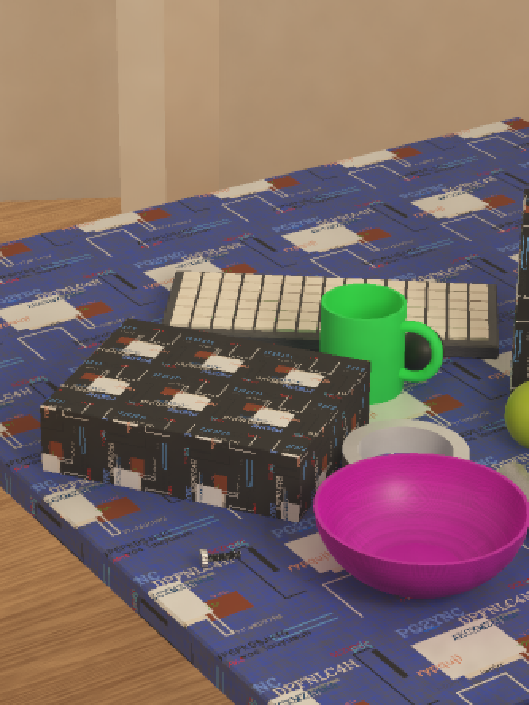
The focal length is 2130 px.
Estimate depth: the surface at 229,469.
1.63 m.

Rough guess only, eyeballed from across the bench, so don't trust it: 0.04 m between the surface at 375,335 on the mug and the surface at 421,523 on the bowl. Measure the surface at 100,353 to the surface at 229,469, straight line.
0.18 m.

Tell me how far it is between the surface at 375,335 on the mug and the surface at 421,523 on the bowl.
0.22 m.

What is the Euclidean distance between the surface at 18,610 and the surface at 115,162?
1.4 m.

